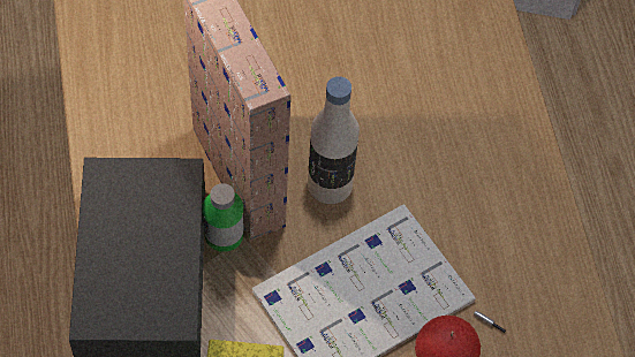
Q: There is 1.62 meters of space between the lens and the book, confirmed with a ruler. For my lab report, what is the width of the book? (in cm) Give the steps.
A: Depth ~ 162.0 cm, as given
Edges: (333, 243), (394, 347)
Span in the image = sqrt((394 - 333)**2 + (347 - 243)**2) = 121 px
Focal length ~ 1390 px
Actual span = depth * span in the image / focal length = 162.0 * 121 / 1390 = 14.1 cm
